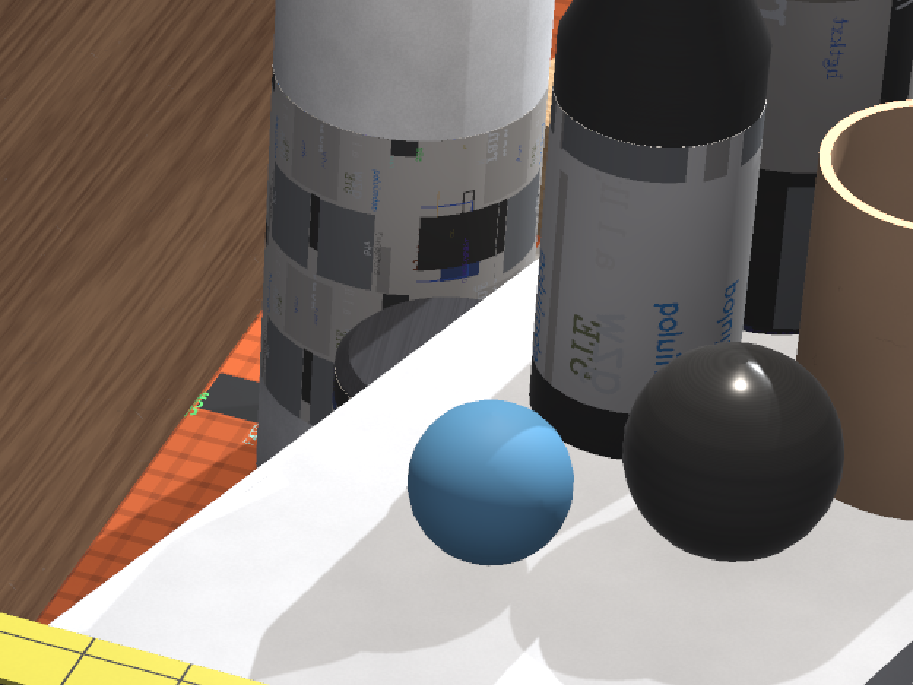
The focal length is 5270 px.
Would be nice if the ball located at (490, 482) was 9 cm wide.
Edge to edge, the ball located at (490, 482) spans 4 cm.
